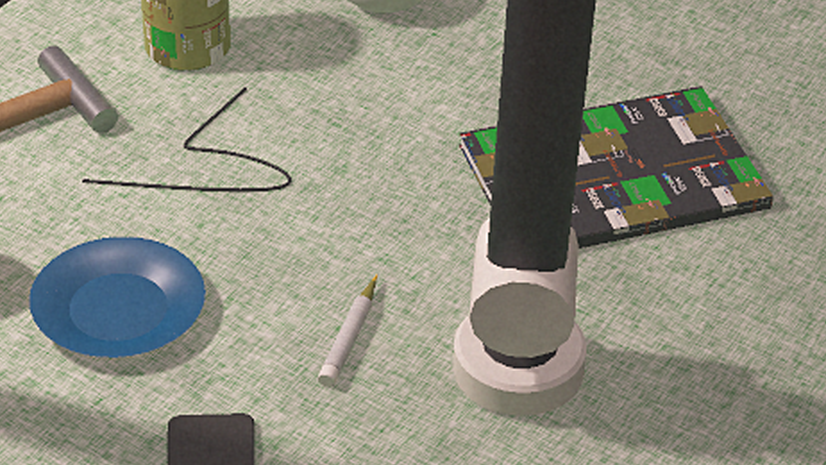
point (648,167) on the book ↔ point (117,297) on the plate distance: 0.49 m
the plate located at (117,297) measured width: 0.15 m
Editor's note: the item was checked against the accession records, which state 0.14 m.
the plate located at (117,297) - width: 0.14 m
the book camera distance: 2.04 m
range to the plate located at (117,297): 1.92 m
